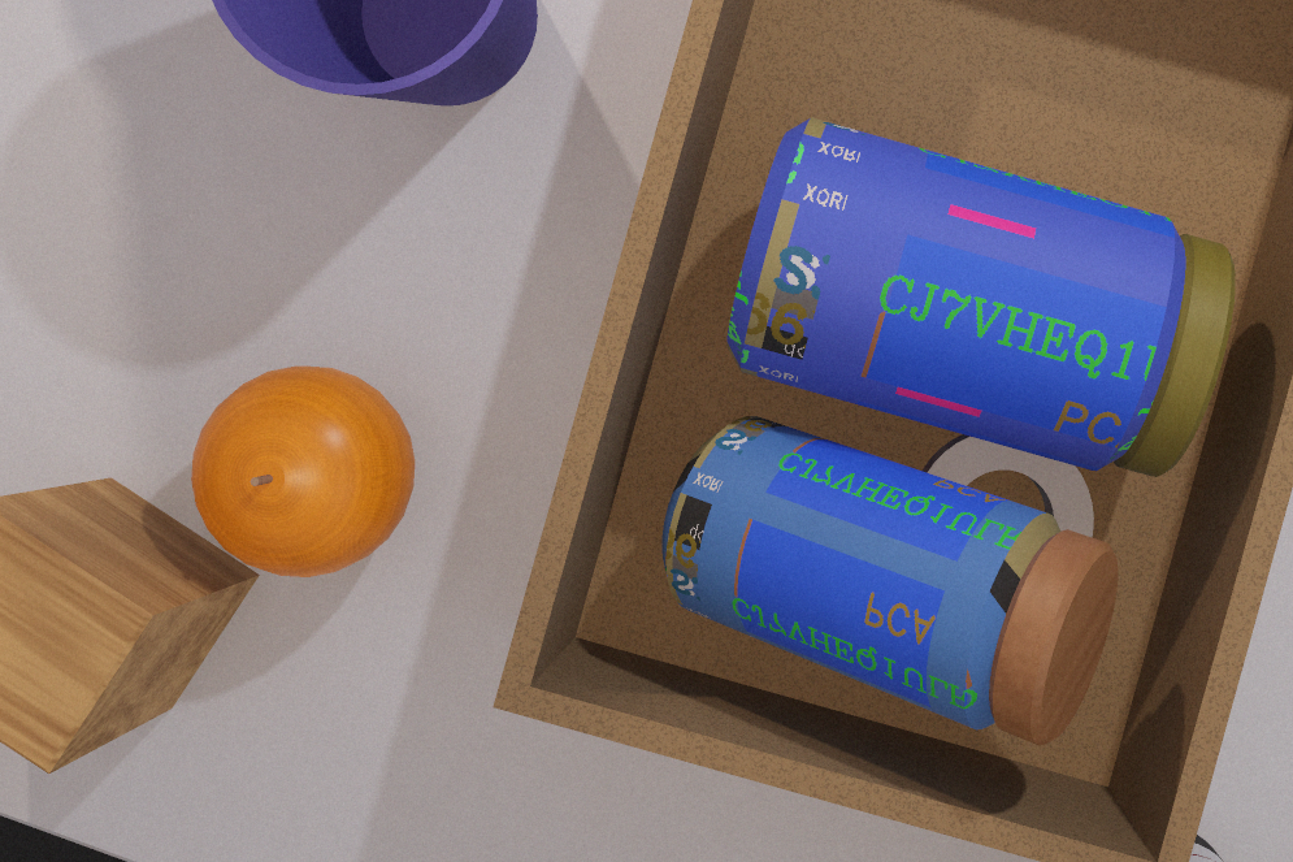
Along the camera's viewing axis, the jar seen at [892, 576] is 392 millimetres out.
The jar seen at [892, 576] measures 61 millimetres across.
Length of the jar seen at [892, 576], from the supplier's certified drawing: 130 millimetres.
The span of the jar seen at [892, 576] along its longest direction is 130 millimetres.
